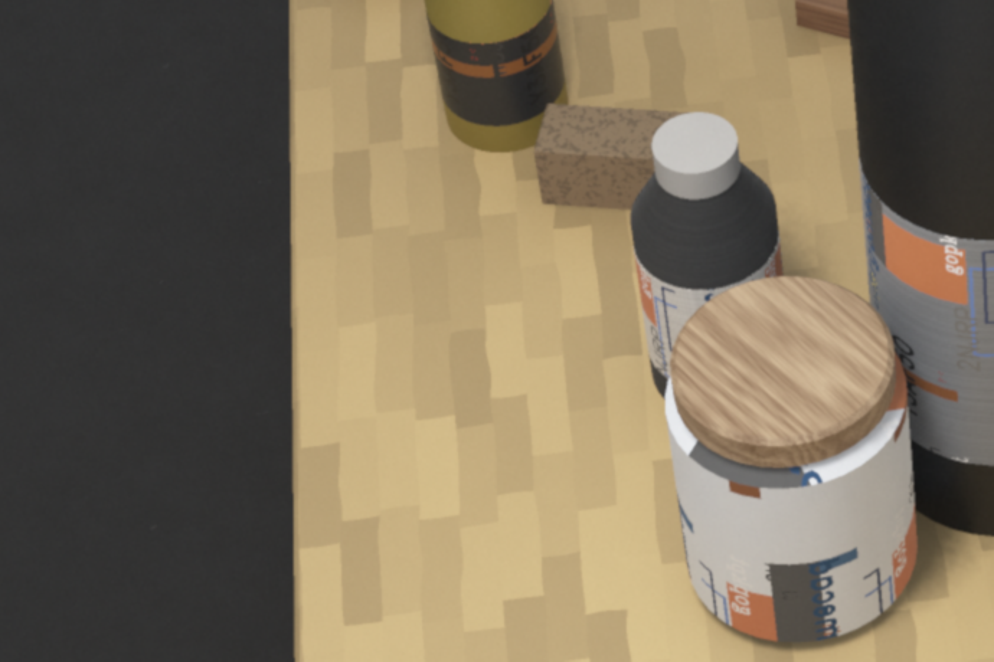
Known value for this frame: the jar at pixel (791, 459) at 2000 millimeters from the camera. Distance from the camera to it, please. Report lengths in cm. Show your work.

Distance from the camera = 200.0 cm (your figure)
No estimate is needed, so the answer is 200.0 cm.
